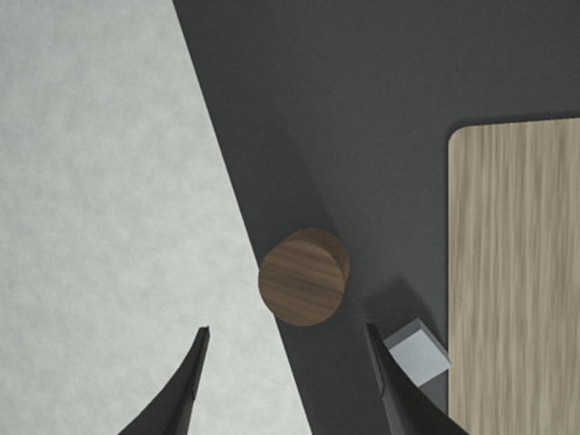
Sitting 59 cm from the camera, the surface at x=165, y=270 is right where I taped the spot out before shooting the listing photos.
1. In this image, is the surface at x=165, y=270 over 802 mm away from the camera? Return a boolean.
False
